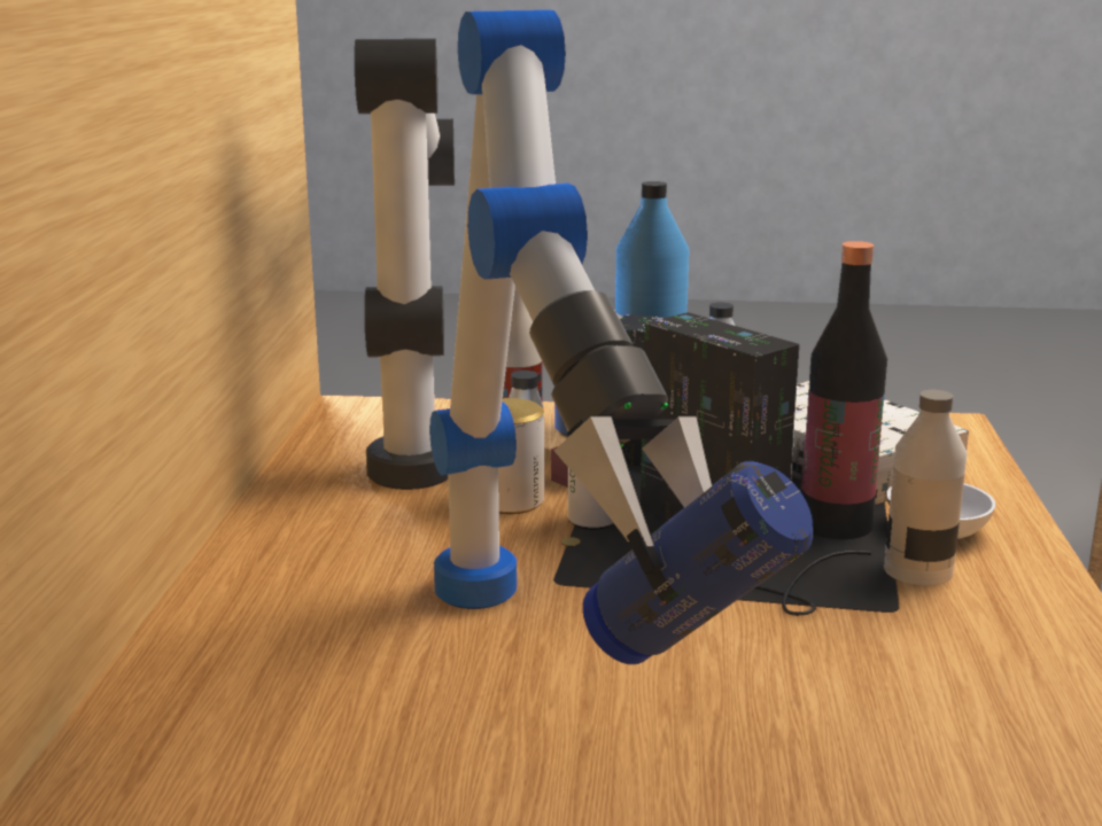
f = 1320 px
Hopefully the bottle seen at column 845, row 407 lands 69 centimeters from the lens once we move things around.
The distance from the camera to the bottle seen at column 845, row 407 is 131.8 centimeters.
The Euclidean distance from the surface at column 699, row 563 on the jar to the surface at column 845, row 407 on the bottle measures 61.5 centimeters.
